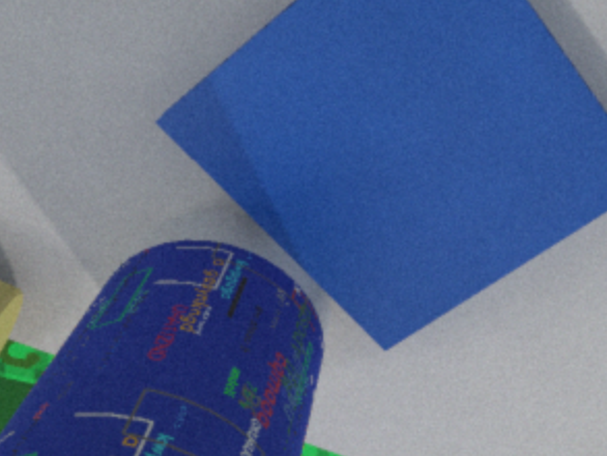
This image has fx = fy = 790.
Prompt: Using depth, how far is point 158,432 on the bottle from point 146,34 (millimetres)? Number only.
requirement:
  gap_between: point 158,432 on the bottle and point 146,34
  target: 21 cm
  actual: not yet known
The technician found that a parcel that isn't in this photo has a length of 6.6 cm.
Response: 94

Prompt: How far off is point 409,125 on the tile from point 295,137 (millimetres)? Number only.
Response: 27

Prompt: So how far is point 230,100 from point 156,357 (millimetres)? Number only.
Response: 62

